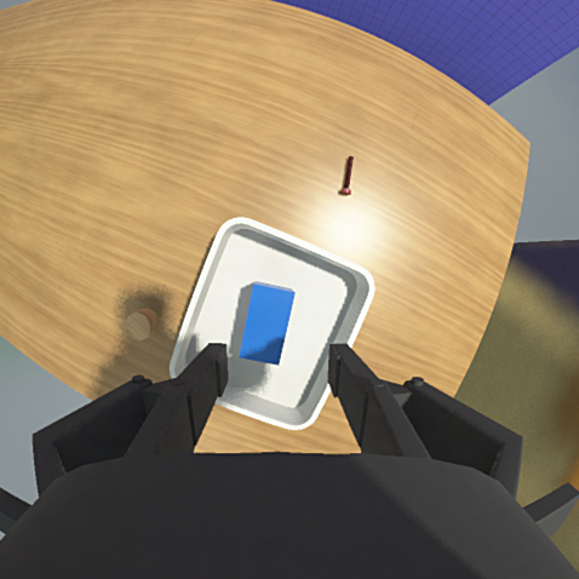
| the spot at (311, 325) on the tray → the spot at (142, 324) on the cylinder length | 15 centimeters. |
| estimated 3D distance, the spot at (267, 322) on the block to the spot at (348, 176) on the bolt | 15 centimeters. |
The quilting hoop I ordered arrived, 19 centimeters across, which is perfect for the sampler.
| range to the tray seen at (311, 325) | 25 centimeters. |
